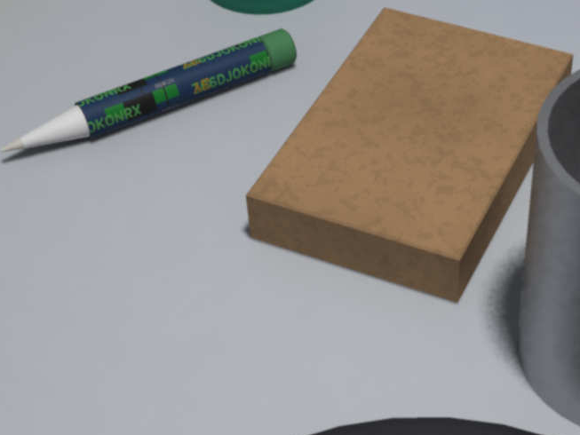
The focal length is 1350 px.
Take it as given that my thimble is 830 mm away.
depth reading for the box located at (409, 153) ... 466 mm
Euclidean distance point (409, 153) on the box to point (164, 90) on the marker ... 104 mm
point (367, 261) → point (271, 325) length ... 39 mm
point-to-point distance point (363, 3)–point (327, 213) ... 151 mm
